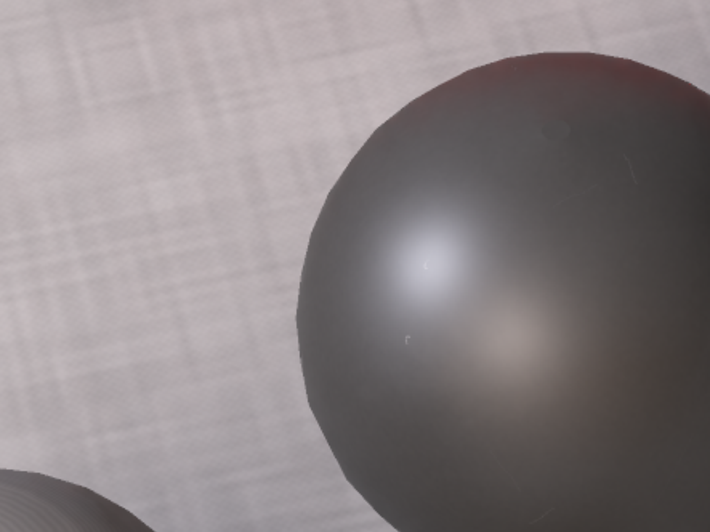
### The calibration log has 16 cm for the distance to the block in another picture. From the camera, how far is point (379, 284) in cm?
50.7 cm

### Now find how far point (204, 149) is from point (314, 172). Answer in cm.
1.4 cm

